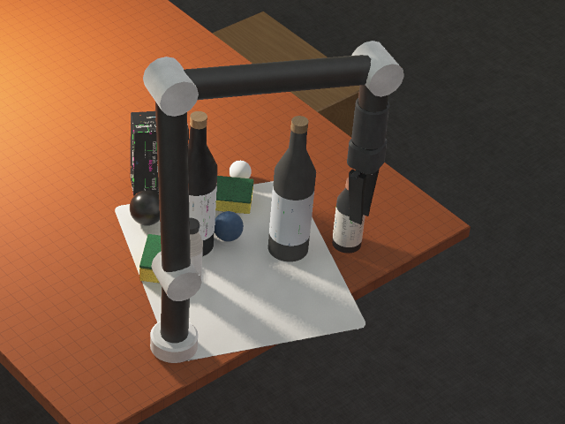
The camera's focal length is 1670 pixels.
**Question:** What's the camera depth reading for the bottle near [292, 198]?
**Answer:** around 299 centimeters

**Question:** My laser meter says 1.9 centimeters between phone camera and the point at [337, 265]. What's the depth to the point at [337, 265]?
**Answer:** I think there's been a mix-up: it looks like 310 centimeters, not 1.9 centimeters.

